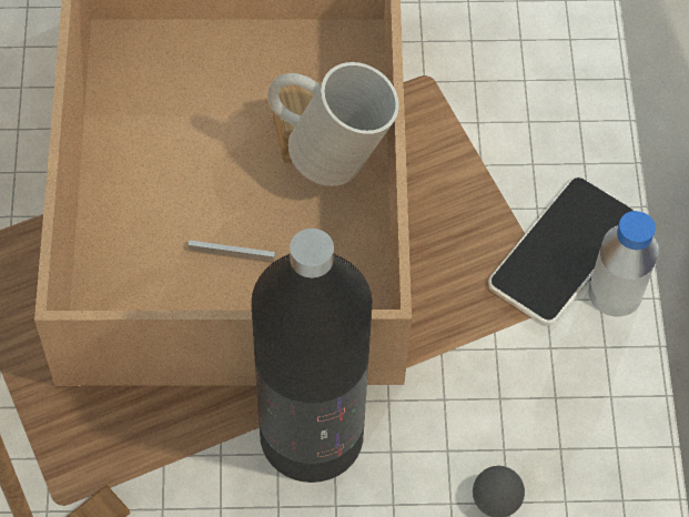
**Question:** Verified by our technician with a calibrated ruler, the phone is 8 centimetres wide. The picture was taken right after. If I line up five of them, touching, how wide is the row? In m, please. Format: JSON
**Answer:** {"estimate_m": 0.4}

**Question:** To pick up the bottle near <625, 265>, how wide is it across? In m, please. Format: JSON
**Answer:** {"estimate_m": 0.06}

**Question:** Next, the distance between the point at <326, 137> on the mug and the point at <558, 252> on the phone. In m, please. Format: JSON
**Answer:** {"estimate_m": 0.28}

